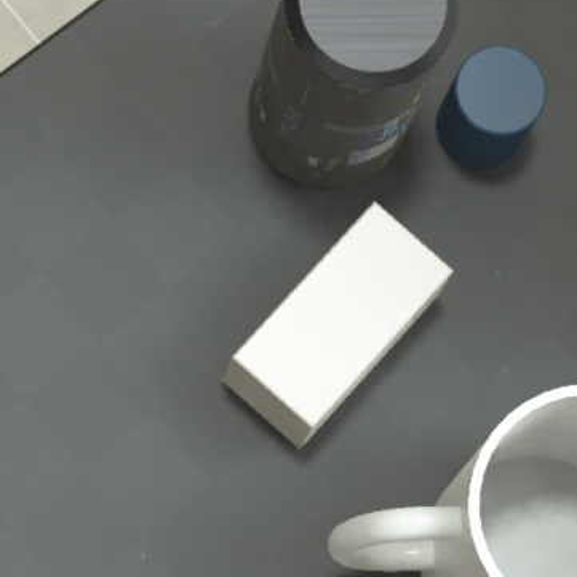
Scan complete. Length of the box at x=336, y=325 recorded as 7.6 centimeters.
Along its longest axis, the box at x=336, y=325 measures 7.6 centimeters.
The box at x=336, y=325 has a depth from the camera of 123.9 centimeters.
